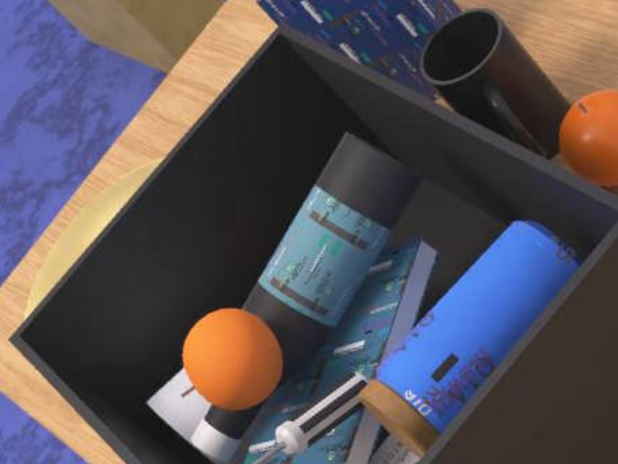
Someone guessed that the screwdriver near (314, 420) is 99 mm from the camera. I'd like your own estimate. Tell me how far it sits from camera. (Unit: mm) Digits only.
1080
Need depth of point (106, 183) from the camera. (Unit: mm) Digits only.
1629
